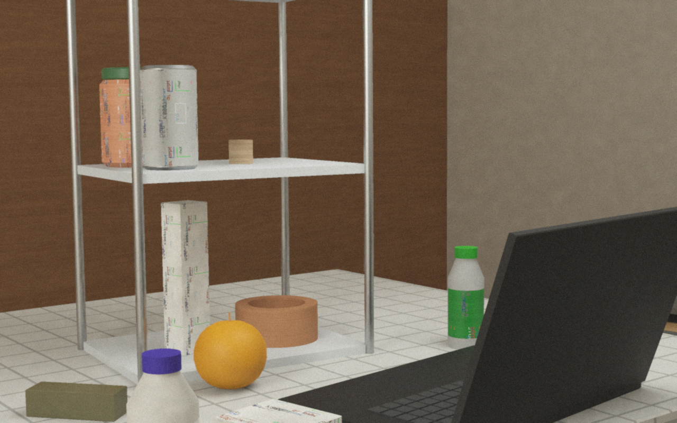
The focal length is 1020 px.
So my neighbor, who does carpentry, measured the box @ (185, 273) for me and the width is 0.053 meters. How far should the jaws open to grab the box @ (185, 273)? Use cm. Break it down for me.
Actual span = 5.3 cm (as stated)
There's nothing to calculate: the width is 5.3 cm.
